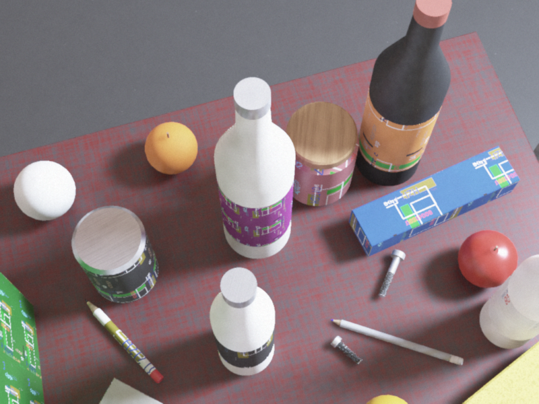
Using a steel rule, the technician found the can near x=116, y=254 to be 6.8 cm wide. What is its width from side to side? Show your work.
Physical size = 6.8 cm (your figure)
Answer: 6.8 cm
